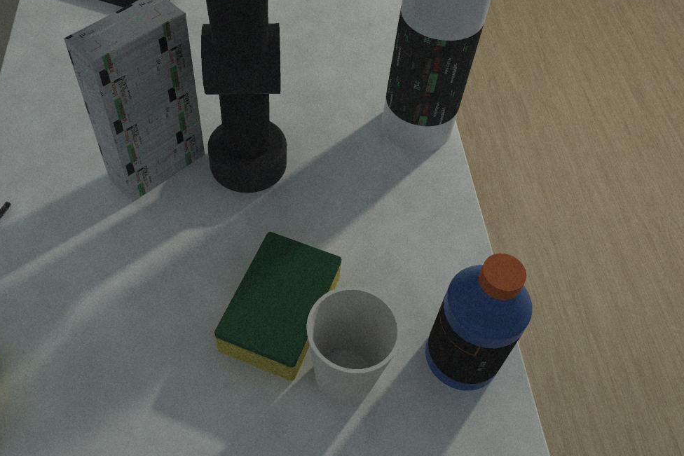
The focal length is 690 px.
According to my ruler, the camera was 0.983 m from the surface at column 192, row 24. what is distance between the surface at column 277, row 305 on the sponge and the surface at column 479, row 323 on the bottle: Straight line: 0.204 m.
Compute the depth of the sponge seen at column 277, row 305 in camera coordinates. The camera is 0.692 m from the sponge seen at column 277, row 305.
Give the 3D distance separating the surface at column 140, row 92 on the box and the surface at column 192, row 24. I get 0.332 m.
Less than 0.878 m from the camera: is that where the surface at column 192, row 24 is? no
